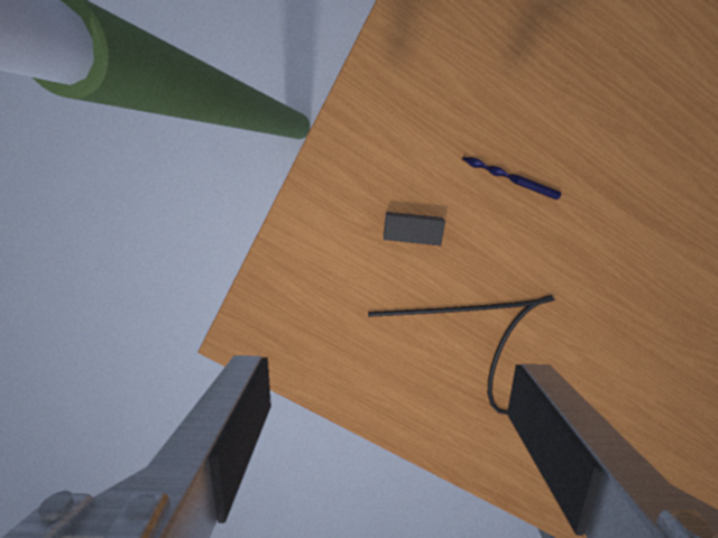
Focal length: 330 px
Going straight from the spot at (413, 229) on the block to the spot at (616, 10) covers 25.3cm.
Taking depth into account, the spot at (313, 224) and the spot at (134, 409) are 188cm apart.
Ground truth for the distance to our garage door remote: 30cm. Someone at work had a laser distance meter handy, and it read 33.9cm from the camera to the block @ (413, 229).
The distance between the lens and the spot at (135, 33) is 34.8cm.
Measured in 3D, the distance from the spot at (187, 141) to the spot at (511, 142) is 126.8cm.
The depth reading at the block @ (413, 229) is 33.9cm.
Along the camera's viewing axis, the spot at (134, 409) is 169.3cm out.
